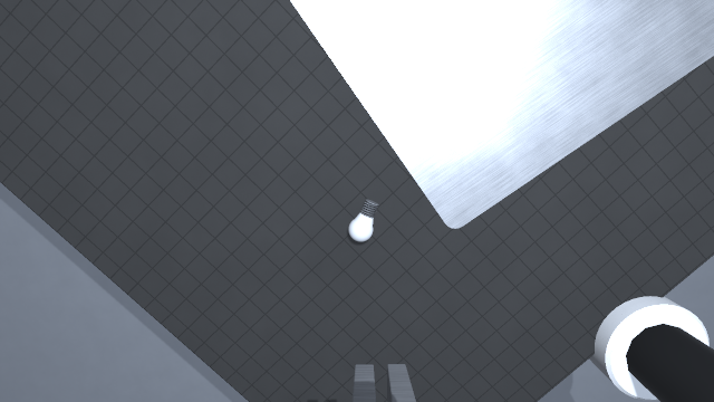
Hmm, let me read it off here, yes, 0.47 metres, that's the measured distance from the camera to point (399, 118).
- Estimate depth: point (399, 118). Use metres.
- 0.47 metres
